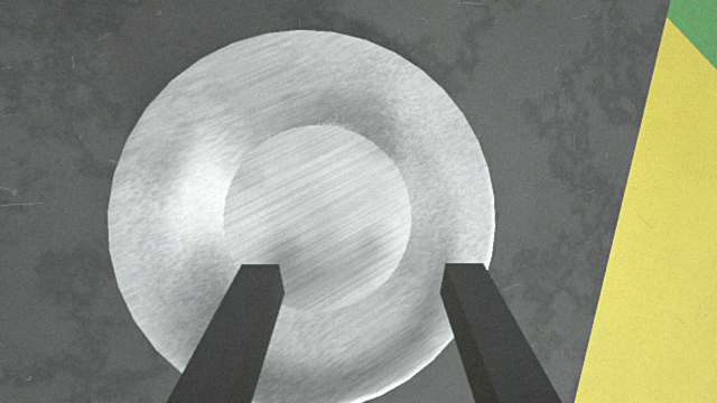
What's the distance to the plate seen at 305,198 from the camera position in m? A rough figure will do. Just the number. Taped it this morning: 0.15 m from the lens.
0.15

